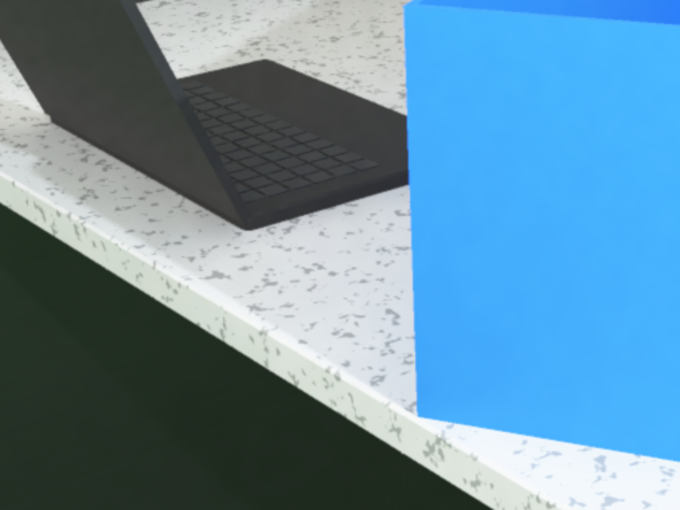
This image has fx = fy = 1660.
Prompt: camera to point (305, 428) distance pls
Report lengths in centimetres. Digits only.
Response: 197.8

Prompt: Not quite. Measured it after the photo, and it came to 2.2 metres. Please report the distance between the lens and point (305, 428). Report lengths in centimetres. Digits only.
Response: 220

